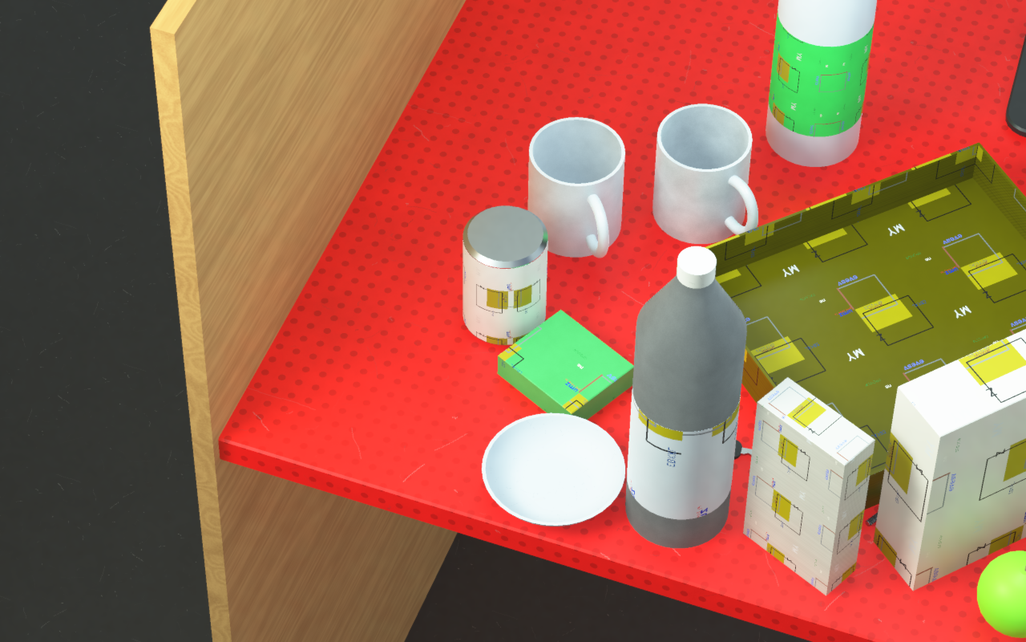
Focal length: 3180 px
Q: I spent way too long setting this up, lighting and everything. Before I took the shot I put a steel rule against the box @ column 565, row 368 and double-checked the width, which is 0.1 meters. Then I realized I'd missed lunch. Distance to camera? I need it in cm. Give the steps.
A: True size = 10.0 cm (given)
Opposite edges: (523, 337), (608, 403)
Size in the image = √((608 - 523)² + (403 - 337)²) = 108 px
Depth = focal length × true size / size in the image = 3180 × 10.0 / 108 = 294.4 cm
